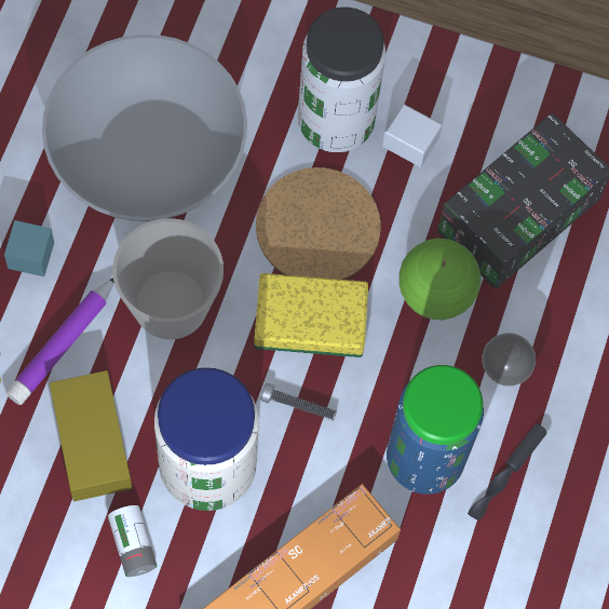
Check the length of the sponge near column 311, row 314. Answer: about 0.3 feet
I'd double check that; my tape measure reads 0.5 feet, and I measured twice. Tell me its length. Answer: 0.5 feet
